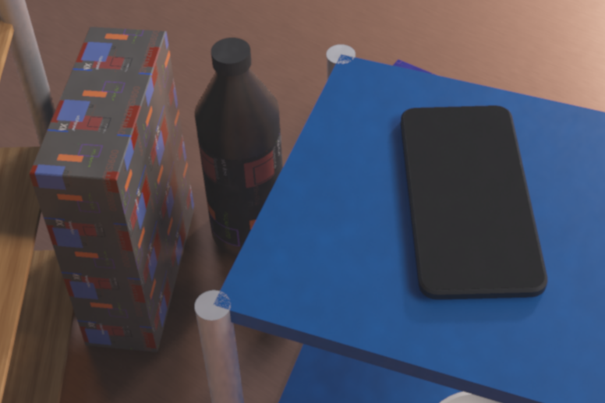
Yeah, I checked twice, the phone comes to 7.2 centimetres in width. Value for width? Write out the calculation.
Physical size = 7.2 cm (as stated)
No estimate is needed, so the answer is 7.2 cm.
